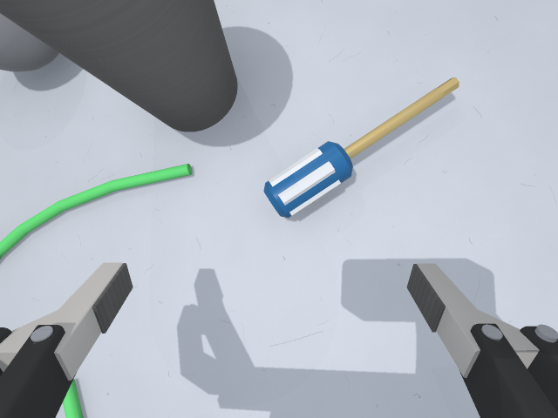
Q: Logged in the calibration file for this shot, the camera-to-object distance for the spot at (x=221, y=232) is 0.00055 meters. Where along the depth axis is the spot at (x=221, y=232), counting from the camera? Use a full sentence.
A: About 0.163 meters, going by the photo. Is 0.00055 meters a typo?
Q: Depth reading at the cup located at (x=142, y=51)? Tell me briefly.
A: 0.107 meters from the camera.
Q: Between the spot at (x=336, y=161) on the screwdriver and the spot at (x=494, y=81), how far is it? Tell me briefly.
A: Straight line: 0.101 meters.
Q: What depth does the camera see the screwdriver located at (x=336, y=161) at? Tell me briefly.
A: The screwdriver located at (x=336, y=161) sits about 0.138 meters away.
